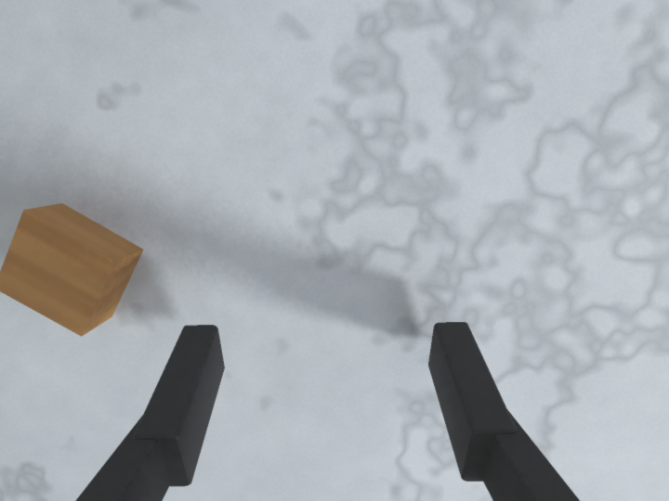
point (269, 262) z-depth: 141 millimeters
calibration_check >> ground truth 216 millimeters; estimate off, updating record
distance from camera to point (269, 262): 216 millimeters
